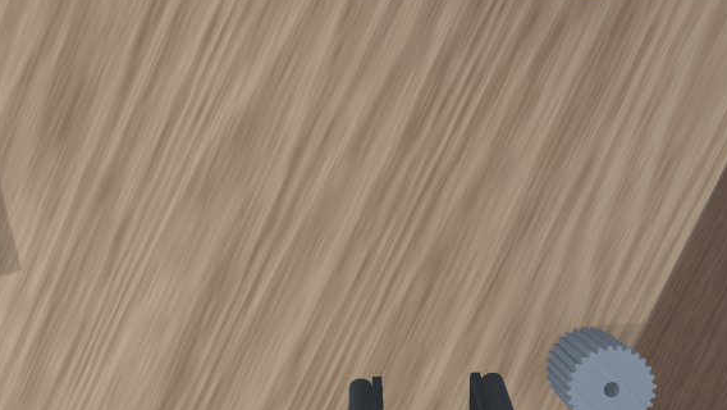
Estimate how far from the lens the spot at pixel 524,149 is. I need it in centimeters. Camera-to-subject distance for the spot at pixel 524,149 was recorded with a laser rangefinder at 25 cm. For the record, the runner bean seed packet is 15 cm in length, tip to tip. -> 25 cm
